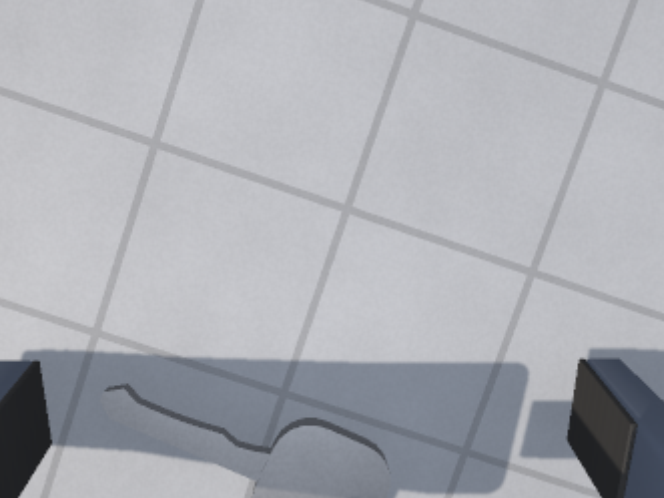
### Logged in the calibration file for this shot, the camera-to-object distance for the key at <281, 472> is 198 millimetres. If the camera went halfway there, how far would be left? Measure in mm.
99 millimetres

